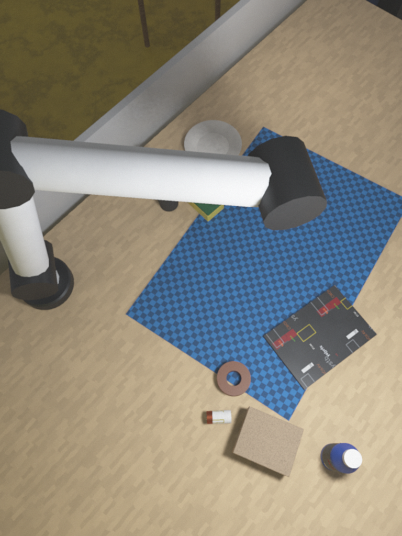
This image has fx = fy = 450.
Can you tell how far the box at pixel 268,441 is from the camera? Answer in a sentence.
Measured from the camera, the box at pixel 268,441 is 87 centimeters away.
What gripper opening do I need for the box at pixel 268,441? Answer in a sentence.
In reality, the box at pixel 268,441 is 11.5 centimeters wide.
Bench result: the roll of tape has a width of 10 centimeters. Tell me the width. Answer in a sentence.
The roll of tape measures 10 centimeters across.
